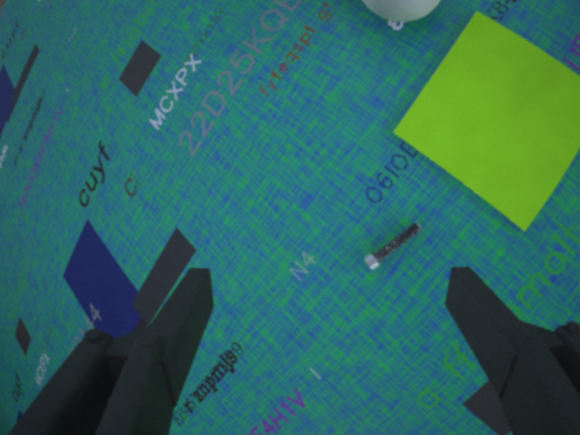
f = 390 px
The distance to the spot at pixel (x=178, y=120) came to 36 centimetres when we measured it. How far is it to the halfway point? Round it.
That comes to 18 centimetres.

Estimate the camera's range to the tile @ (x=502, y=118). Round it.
The depth is 23 centimetres.

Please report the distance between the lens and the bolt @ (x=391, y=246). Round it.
The depth is 26 centimetres.

